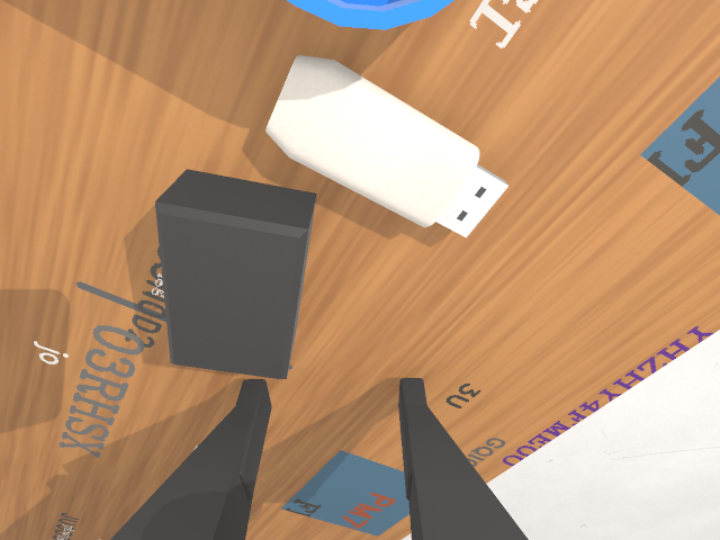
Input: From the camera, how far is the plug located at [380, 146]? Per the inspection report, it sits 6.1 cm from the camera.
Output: 6.1 cm
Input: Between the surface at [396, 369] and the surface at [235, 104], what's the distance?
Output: 6.7 cm
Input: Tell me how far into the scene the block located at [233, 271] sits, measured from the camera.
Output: 6.4 cm
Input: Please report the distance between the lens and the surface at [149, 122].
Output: 6.5 cm
